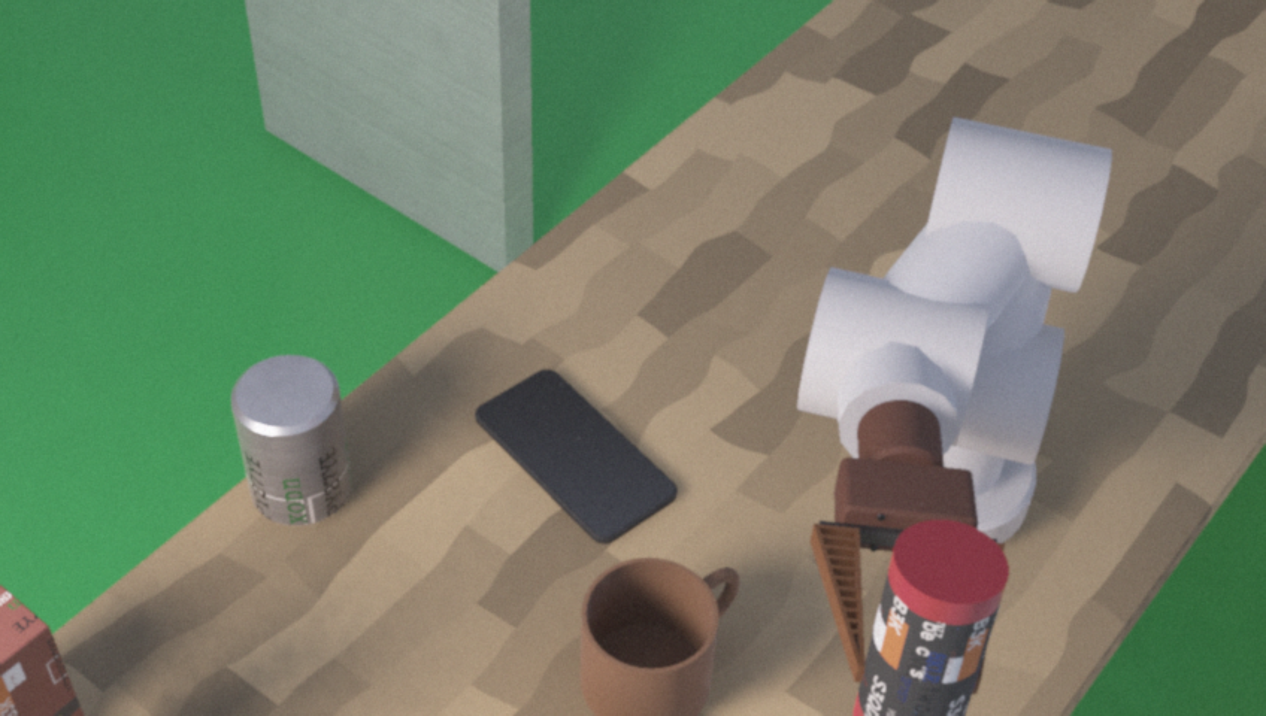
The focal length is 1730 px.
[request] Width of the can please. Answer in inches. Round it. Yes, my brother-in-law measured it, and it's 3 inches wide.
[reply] 3 inches
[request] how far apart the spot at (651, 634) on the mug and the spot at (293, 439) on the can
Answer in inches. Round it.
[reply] approx. 12 inches
